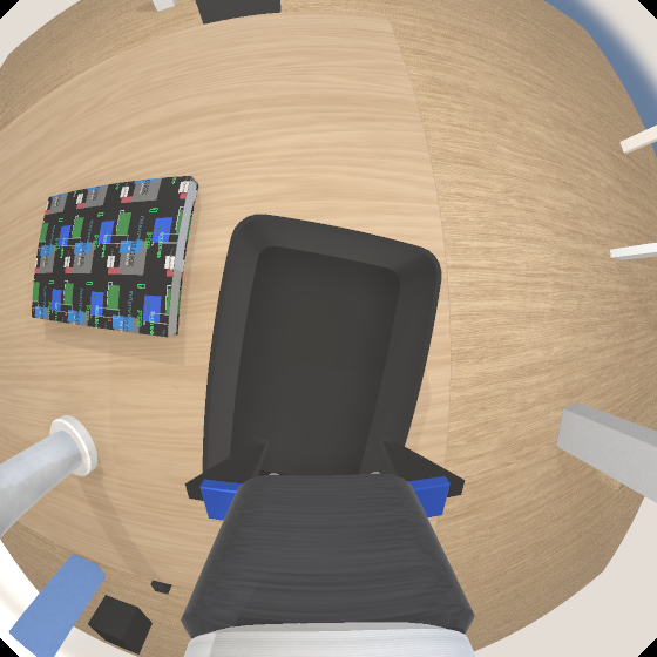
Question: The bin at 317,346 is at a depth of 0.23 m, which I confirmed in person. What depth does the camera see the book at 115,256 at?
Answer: 0.194 m from the camera.

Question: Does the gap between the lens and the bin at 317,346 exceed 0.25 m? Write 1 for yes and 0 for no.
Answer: 0

